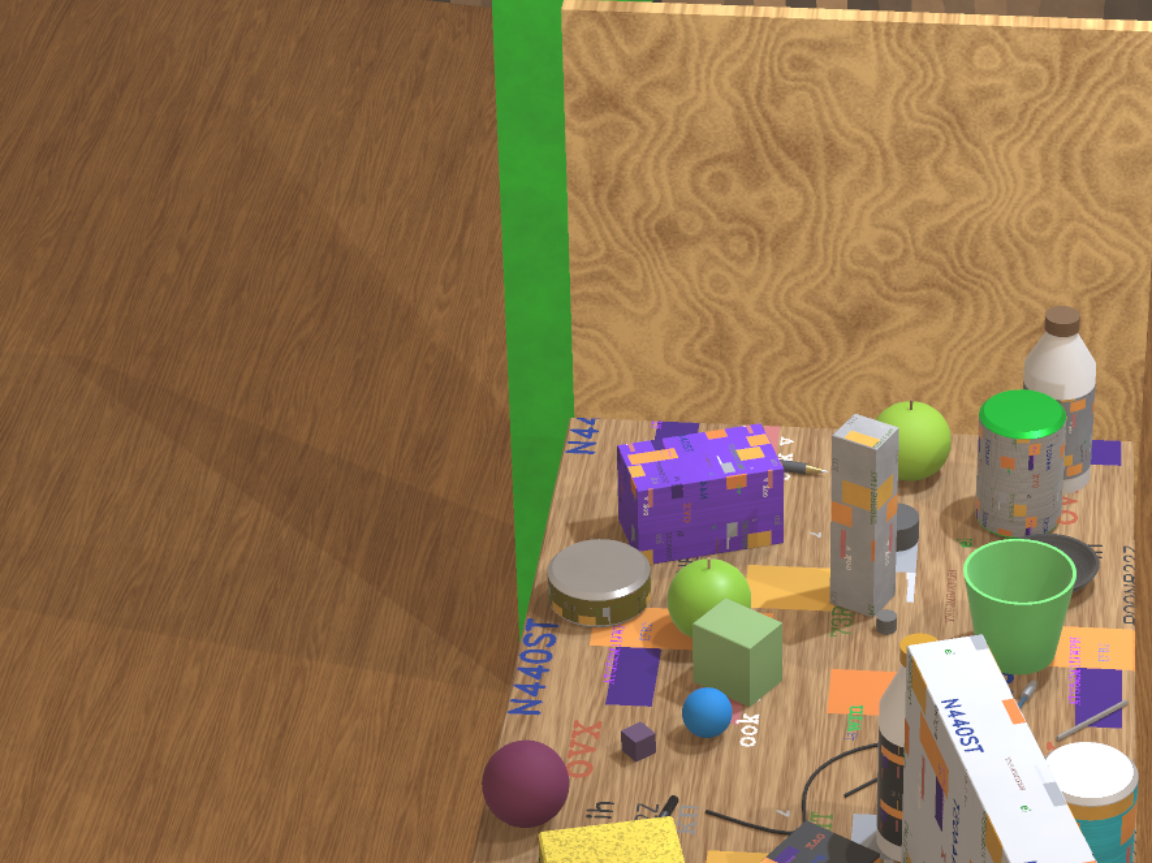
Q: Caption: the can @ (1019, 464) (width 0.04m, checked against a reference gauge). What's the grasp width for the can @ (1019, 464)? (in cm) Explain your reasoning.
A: True size ≈ 4.0 cm (your figure)
Answer: 4.0 cm
